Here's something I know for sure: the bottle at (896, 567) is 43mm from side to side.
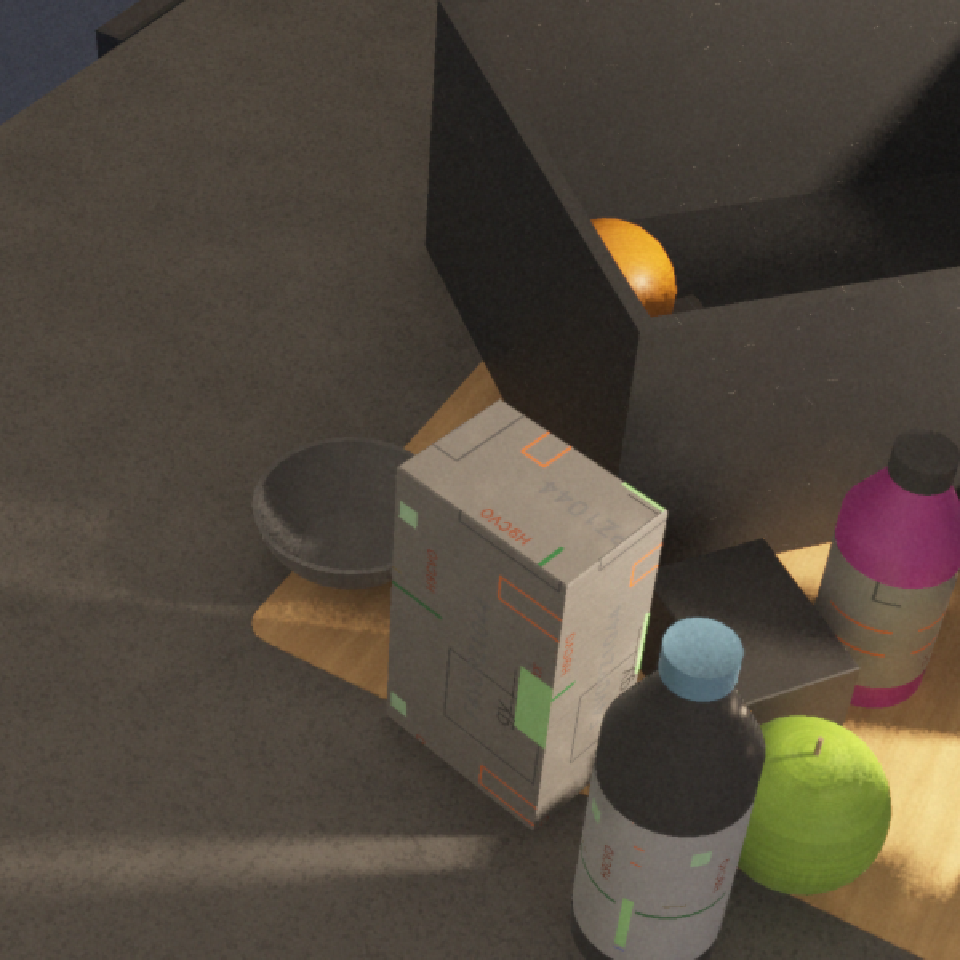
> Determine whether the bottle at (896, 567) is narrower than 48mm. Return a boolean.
True
